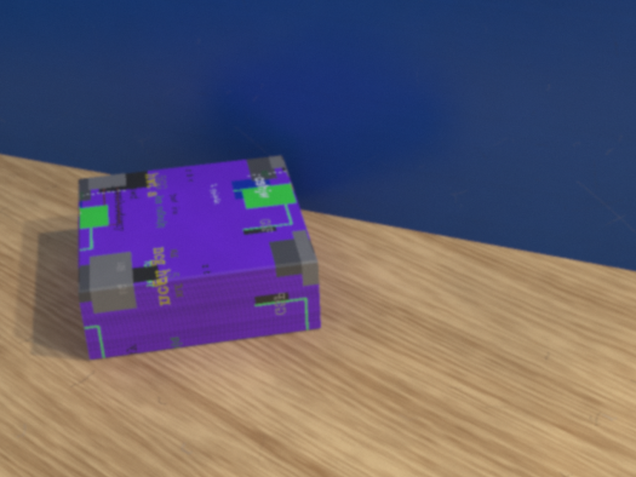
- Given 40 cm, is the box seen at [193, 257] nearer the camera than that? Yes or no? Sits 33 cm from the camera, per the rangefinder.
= Yes.
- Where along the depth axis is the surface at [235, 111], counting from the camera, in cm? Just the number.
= 39
